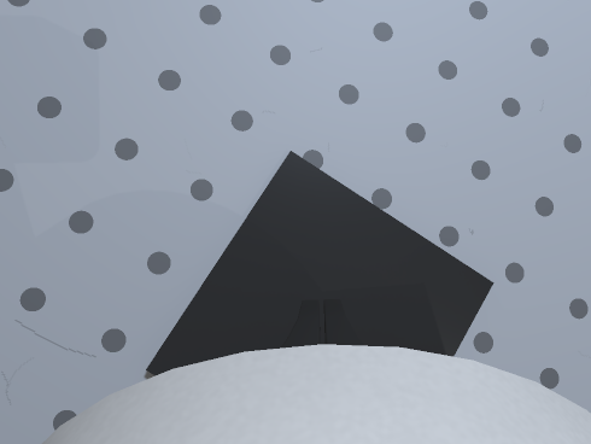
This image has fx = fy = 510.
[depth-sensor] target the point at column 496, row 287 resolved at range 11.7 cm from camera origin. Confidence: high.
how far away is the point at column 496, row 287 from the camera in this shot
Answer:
11.7 cm
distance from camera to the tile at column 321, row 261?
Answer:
11.2 cm
